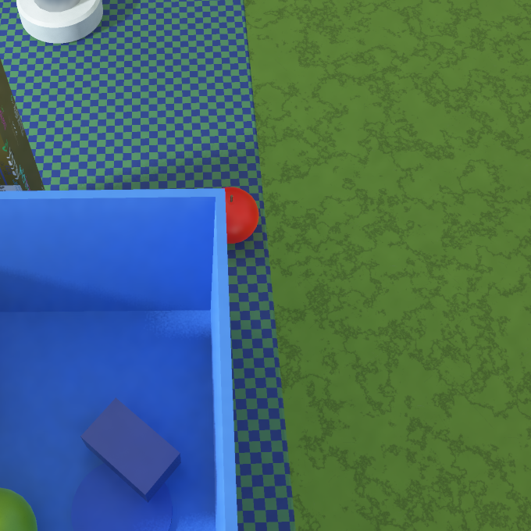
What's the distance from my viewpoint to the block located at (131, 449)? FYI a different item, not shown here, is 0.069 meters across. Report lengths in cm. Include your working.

Actual size: about 4.8 cm
Edge pixels: (113, 470), (151, 428)
Size in pixels = sqrt((151 - 113)^2 + (470 - 428)^2) = 57 px
Focal length: about 710 px
Depth = focal length * actual size / size in pixels = 710 * 4.8 / 57 = 59.8 cm
